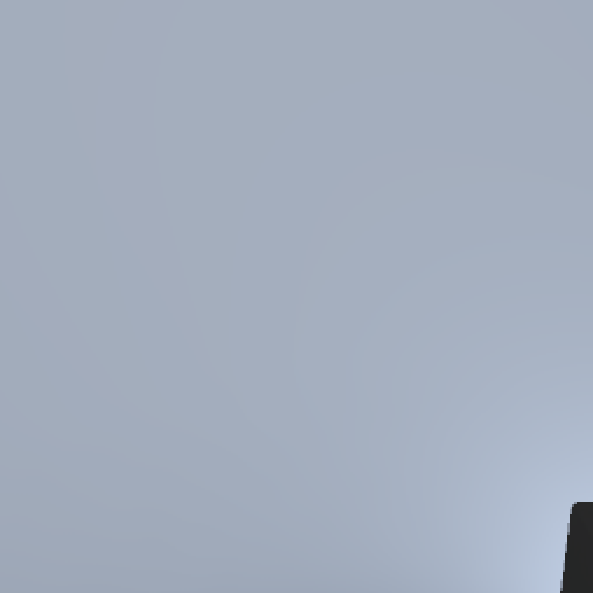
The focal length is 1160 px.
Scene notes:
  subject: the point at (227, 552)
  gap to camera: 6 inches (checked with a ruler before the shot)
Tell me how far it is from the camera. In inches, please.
6 inches
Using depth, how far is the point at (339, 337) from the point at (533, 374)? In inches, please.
1 inch
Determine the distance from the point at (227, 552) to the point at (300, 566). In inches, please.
0.4 inches
